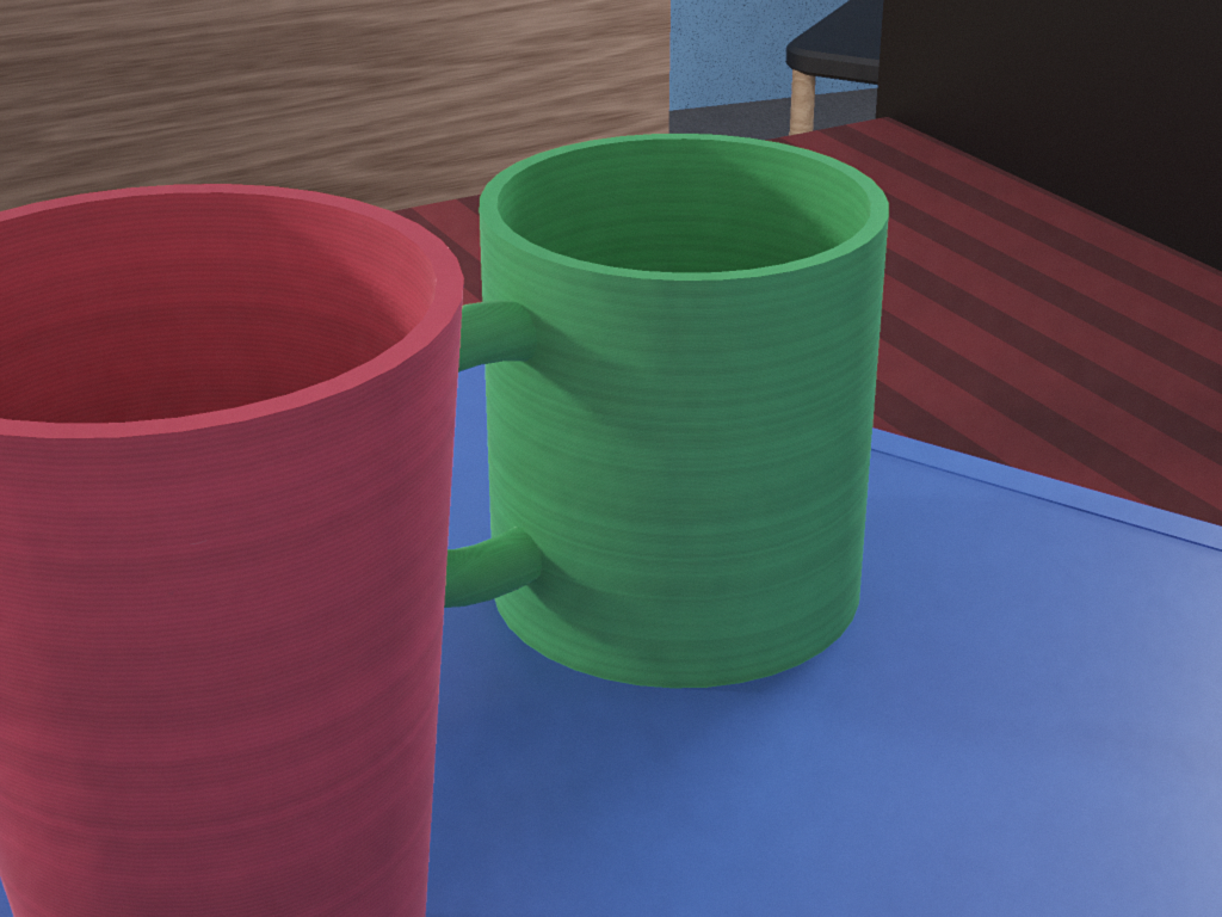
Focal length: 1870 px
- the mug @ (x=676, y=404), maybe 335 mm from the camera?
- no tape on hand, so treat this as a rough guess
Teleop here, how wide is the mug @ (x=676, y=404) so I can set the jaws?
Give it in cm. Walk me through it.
Depth: about 32.2 cm
Endpoints: (486, 395), (872, 425)
Apparent span = sqrt((872 - 486)^2 + (425 - 395)^2) = 387 px
True span = depth * apparent span / focal length = 32.2 * 387 / 1870 = 6.7 cm
